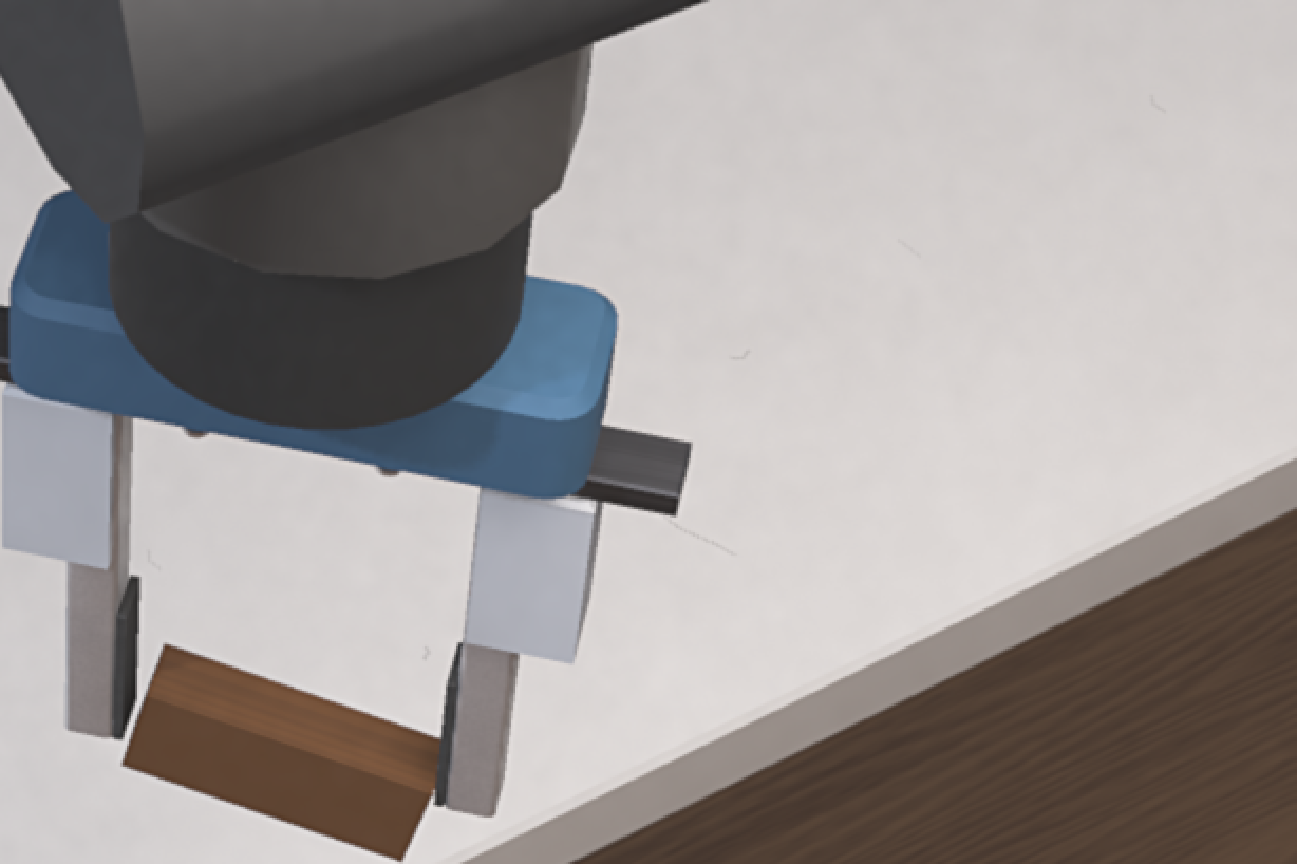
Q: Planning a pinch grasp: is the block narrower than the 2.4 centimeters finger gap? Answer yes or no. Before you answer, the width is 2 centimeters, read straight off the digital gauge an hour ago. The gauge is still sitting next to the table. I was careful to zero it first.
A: yes
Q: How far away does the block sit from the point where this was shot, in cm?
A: 68.5
